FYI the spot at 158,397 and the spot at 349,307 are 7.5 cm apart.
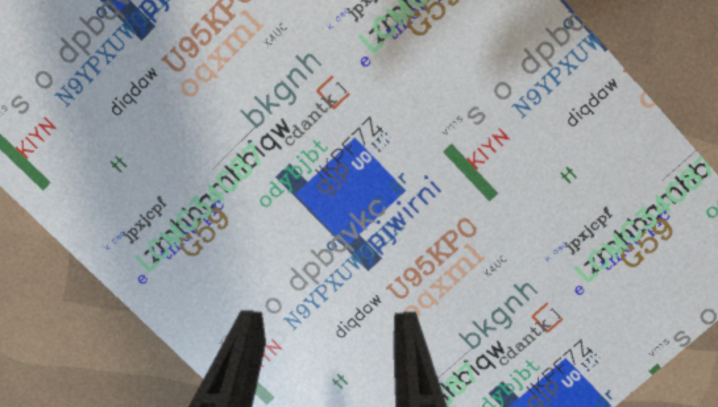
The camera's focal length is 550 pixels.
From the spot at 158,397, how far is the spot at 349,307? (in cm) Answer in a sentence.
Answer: No need to estimate: it's 7.5 cm.
